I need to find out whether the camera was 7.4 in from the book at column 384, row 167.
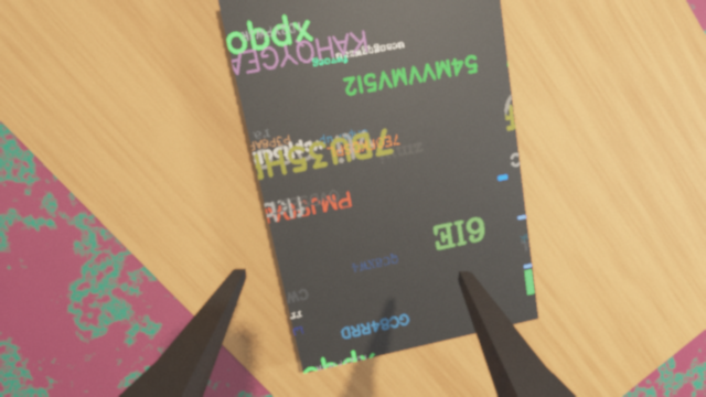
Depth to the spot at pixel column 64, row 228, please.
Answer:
8 in
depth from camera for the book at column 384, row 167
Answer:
7.9 in
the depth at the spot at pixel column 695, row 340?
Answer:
9.9 in
